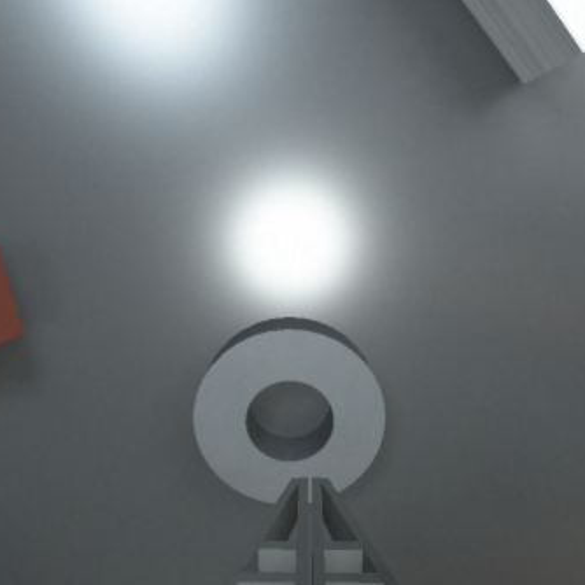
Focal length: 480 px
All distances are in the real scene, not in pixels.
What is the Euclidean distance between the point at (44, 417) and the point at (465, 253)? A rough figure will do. 17 centimetres
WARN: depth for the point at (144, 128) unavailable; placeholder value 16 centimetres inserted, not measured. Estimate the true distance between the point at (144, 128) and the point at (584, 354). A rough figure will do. 18 centimetres
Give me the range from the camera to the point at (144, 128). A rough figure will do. 17 centimetres
